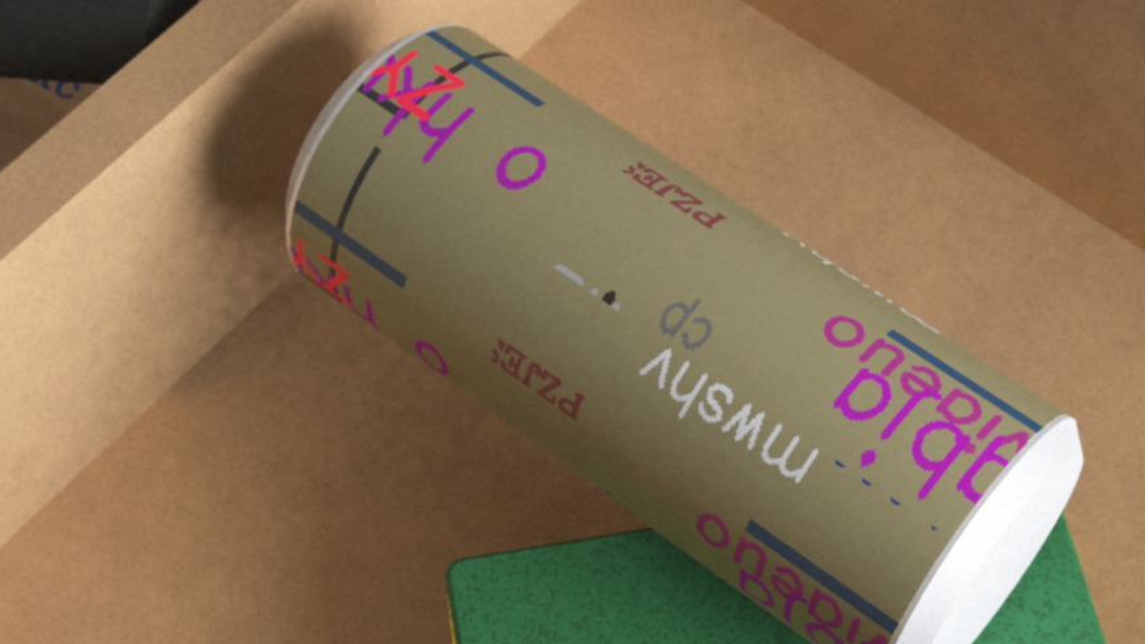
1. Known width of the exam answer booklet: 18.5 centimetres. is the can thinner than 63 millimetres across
Yes.
